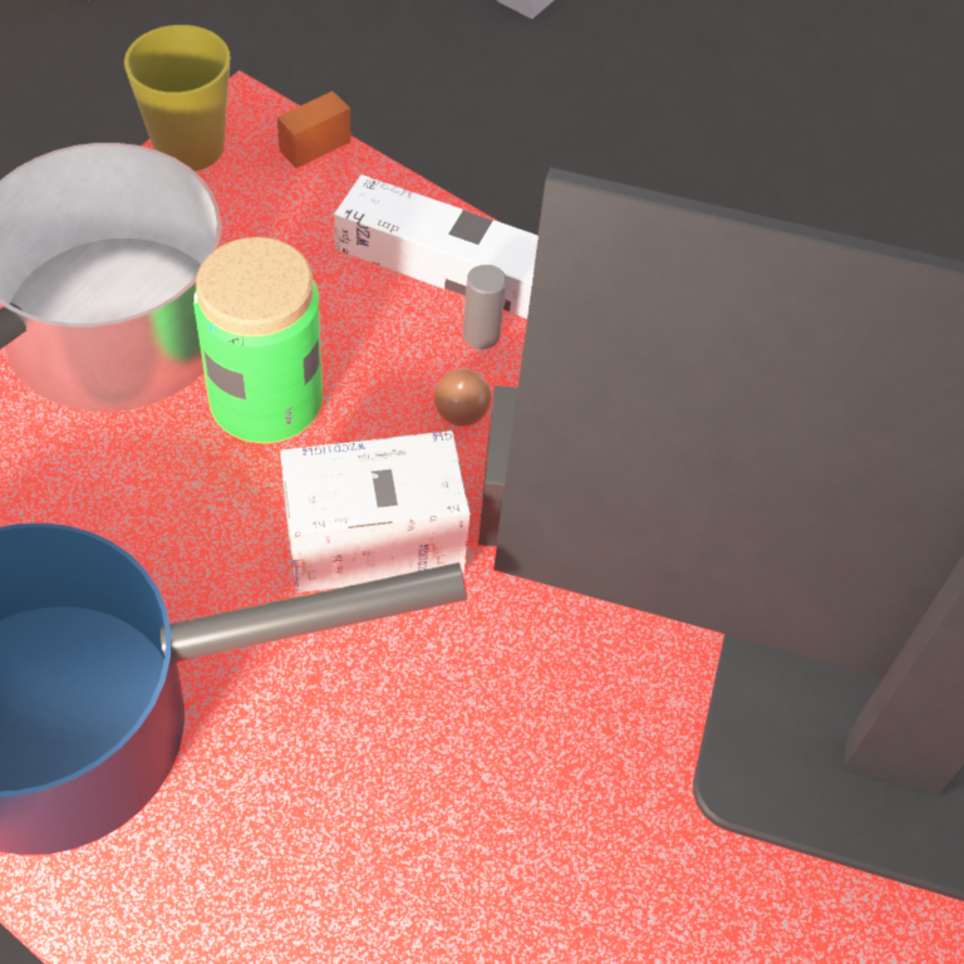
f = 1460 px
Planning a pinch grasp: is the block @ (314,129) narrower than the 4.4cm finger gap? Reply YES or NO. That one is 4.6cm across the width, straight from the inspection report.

NO

